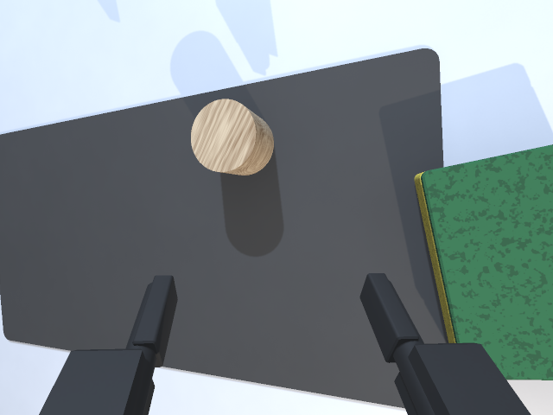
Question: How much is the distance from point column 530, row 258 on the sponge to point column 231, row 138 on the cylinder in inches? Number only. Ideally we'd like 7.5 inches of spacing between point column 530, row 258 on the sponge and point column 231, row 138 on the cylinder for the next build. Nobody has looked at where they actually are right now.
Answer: 6.3

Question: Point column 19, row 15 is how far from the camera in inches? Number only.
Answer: 10.6

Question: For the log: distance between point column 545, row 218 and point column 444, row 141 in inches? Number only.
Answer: 2.4

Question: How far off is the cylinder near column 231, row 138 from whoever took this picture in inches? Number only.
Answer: 6.8

